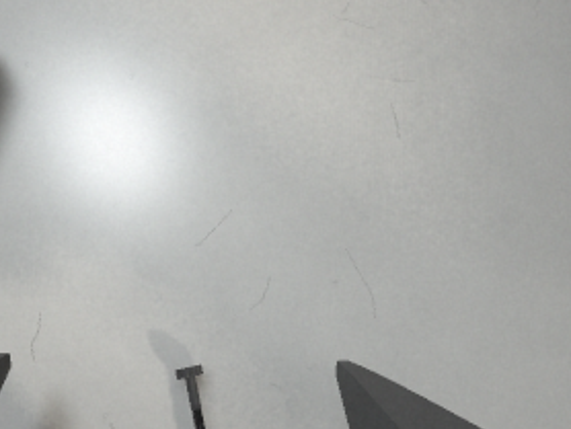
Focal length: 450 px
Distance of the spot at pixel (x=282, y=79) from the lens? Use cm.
19.9
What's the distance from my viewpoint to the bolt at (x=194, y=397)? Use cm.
14.8
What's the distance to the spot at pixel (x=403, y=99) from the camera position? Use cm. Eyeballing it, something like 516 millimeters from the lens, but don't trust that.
20.1
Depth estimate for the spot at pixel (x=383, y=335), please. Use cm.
16.9
